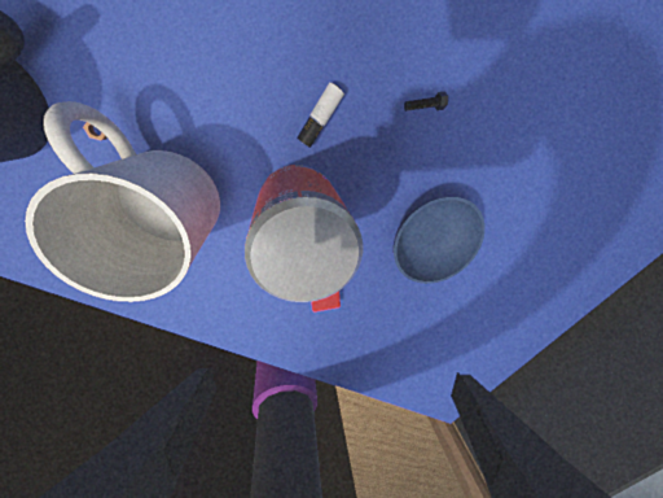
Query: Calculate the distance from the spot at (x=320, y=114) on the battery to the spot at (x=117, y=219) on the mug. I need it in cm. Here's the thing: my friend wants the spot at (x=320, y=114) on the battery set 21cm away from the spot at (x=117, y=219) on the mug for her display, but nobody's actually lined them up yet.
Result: 19
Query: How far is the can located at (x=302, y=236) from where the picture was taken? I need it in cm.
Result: 15.6
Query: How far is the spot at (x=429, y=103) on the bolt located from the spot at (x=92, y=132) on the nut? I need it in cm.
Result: 27.1
